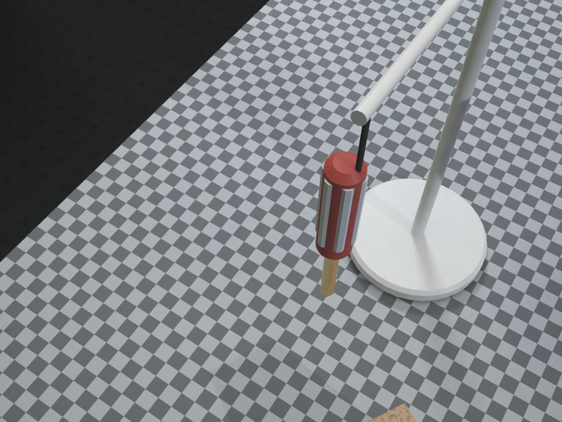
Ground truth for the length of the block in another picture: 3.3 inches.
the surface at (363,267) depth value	20.6 inches
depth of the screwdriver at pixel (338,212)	9.9 inches
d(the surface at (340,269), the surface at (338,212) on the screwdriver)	11.4 inches
